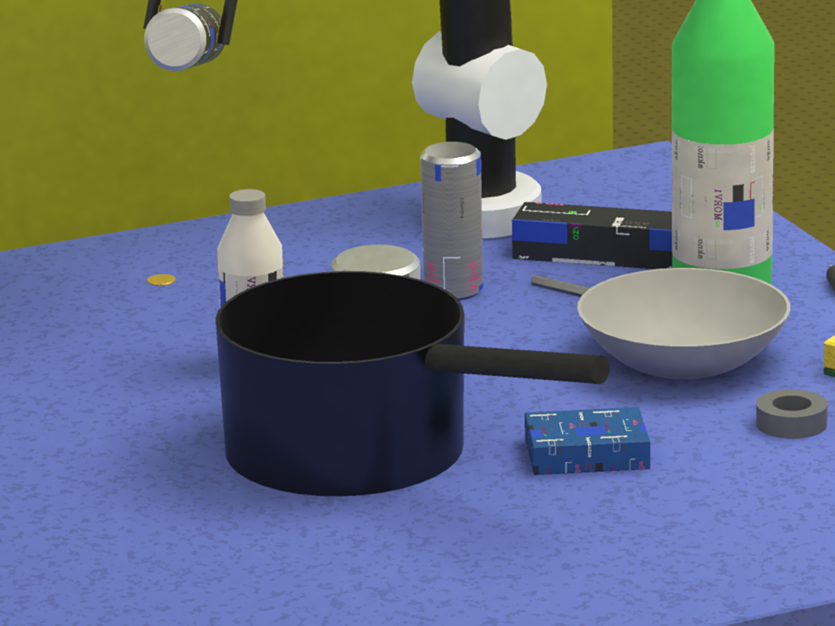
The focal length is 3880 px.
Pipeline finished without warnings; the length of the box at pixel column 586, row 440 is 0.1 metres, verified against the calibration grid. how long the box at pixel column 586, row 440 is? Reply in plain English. The overall length of the box at pixel column 586, row 440 works out to 0.1 metres.
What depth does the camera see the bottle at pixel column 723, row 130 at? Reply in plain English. The camera is separated from the bottle at pixel column 723, row 130 by 3.43 metres.
